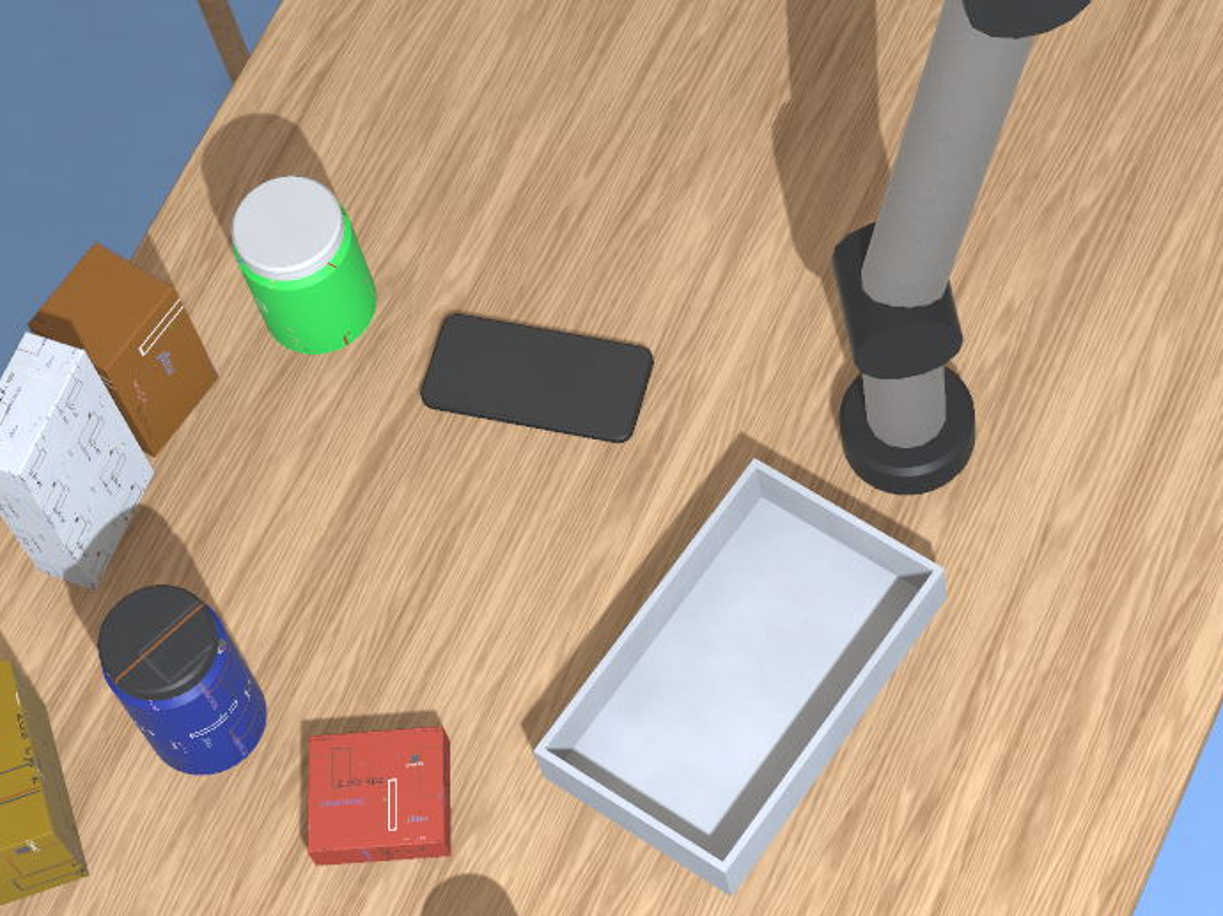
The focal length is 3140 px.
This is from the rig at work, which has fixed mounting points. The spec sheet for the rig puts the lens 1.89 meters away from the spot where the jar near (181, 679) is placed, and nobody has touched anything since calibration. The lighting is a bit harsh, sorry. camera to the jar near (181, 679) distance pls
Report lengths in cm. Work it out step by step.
Depth ≈ 189.0 cm (from the question)
No estimate is needed, so the answer is 189.0 cm.
